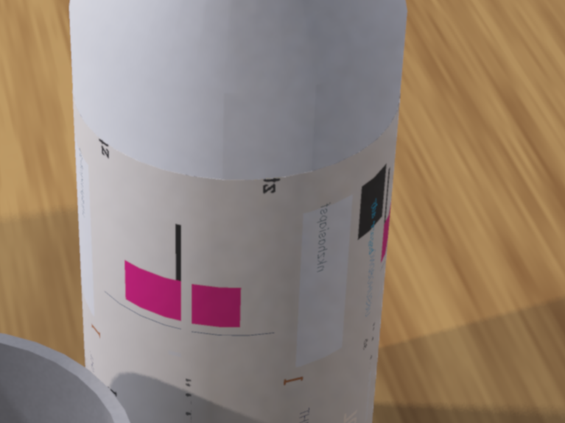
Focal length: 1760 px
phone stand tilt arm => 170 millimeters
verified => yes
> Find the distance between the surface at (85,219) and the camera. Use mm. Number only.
382
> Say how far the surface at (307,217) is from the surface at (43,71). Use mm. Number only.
269
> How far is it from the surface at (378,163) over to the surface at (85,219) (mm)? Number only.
66
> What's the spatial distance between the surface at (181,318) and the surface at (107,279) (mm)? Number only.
20
